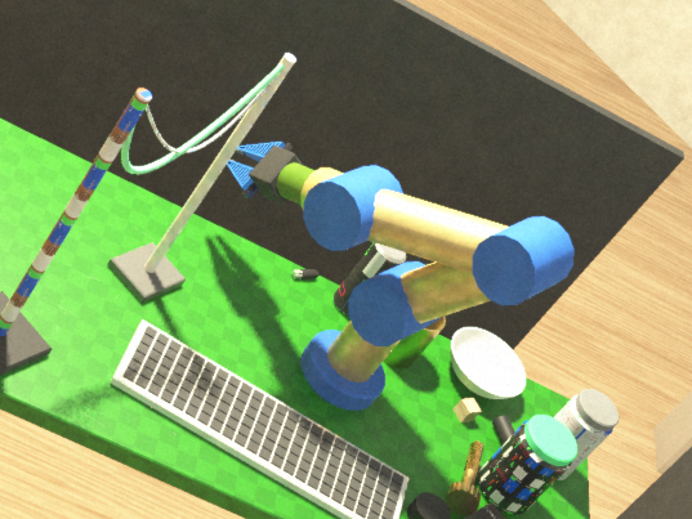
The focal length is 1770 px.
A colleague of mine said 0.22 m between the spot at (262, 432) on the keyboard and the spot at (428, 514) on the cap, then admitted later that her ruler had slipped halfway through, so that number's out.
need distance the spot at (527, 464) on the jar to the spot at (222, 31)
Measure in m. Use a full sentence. Going straight from the spot at (527, 464) on the jar to the spot at (222, 31) covers 0.88 m.
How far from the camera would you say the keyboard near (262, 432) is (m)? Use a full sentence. Seen from the camera, the keyboard near (262, 432) lies at a depth of 2.37 m.
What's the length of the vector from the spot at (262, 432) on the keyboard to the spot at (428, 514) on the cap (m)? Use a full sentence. A straight line from the spot at (262, 432) on the keyboard to the spot at (428, 514) on the cap would be 0.26 m long.
